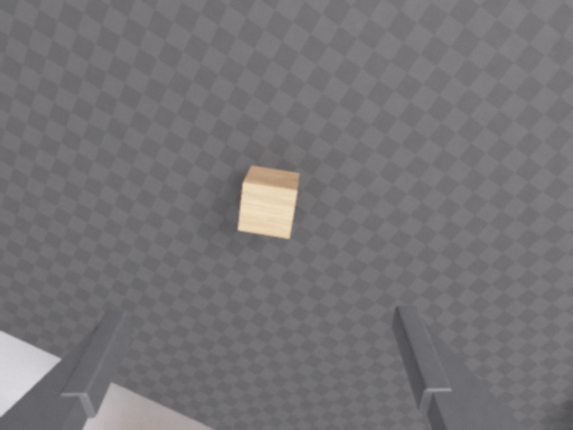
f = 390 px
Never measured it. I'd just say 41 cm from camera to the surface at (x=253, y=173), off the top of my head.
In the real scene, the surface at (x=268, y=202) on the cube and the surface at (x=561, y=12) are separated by 20 cm, point to point.
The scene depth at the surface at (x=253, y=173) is 26 cm.
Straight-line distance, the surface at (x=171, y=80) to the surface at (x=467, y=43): 18 cm.
